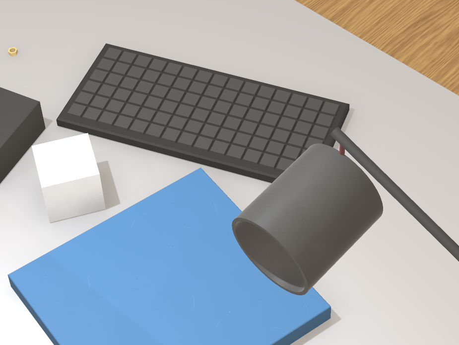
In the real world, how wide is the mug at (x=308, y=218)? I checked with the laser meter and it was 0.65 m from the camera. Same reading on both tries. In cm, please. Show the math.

Depth ≈ 65.0 cm, as given
Opposite edges: (273, 182), (344, 253)
Apparent size = √((344 - 273)² + (253 - 182)²) = 100 px
Focal length ≈ 1250 px
Actual size = depth × apparent size / focal length = 65.0 × 100 / 1250 = 5.2 cm
